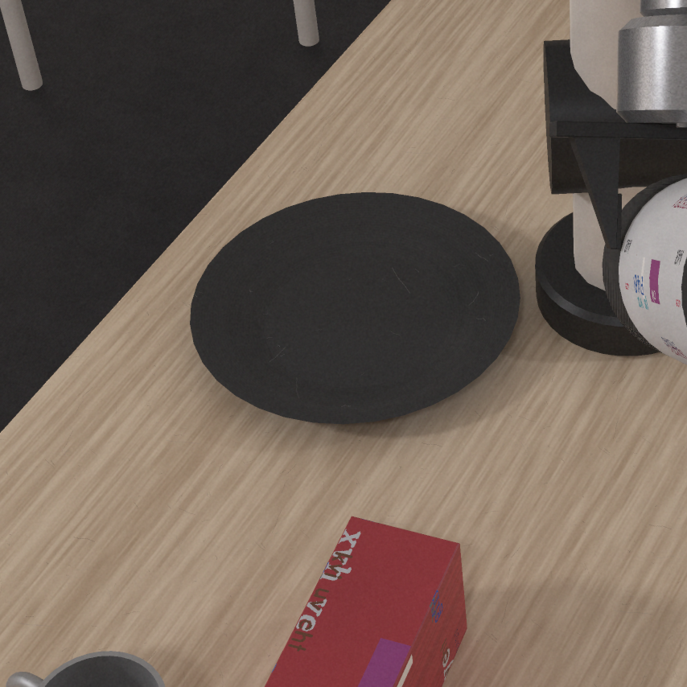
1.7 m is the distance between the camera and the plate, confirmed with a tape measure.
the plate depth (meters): 1.7
